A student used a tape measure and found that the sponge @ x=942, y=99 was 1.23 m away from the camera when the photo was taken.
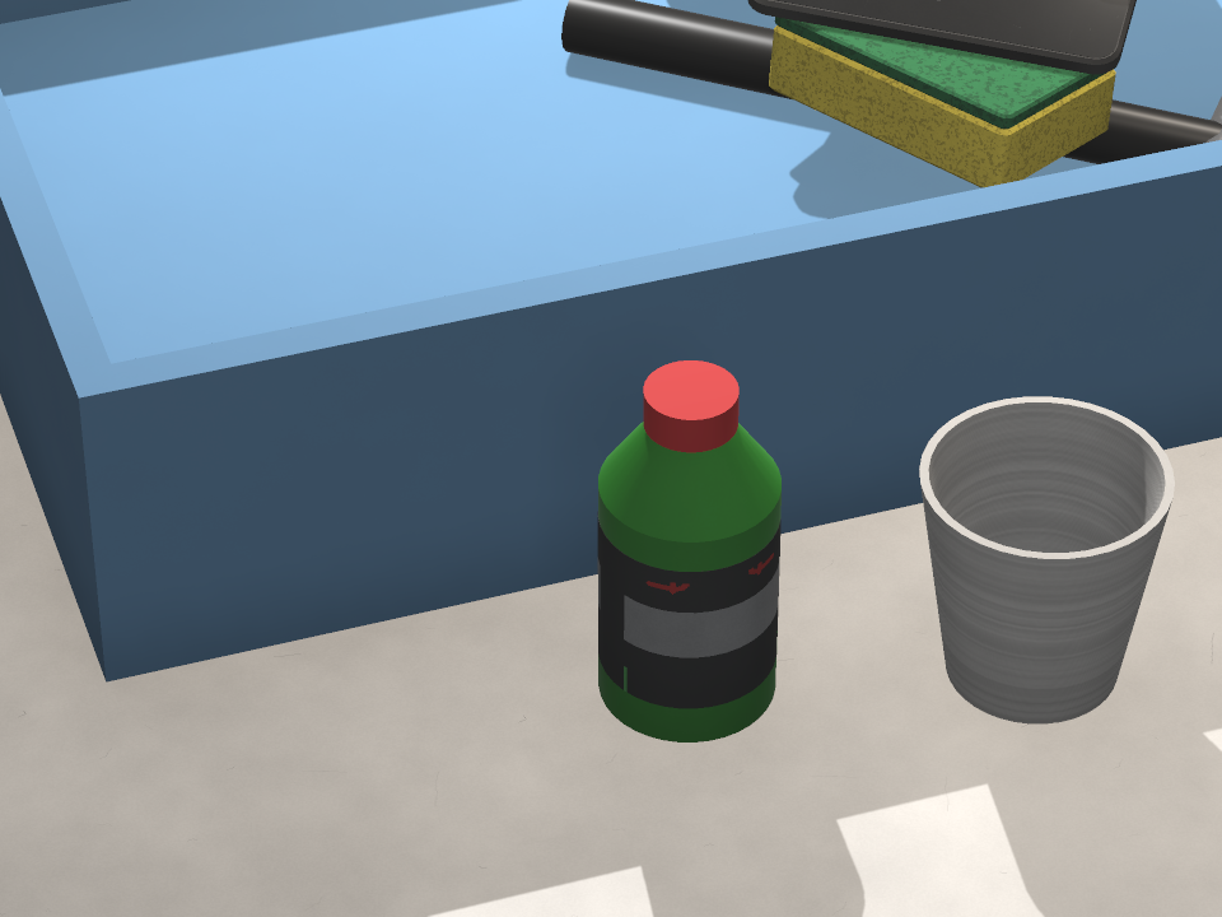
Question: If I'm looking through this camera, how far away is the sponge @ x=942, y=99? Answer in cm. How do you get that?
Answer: Depth ≈ 123.0 cm, as given
No estimate is needed, so the answer is 123.0 cm.
